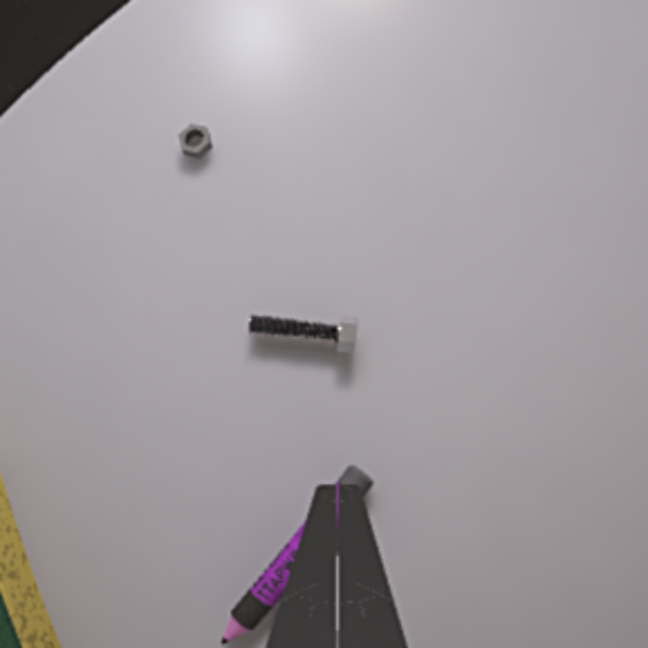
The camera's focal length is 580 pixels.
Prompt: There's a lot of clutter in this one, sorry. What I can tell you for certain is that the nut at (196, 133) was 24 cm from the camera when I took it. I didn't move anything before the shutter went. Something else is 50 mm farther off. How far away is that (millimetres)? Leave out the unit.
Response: 290

